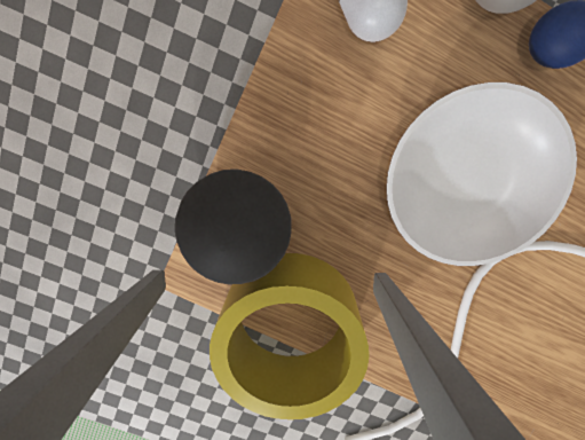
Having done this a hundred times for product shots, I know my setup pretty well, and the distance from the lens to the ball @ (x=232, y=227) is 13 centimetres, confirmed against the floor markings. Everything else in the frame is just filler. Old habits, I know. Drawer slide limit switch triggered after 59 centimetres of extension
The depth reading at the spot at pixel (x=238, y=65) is 16 centimetres.
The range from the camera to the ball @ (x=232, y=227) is 13 centimetres.
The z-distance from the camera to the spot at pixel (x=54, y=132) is 17 centimetres.
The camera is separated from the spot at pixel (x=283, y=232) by 14 centimetres.
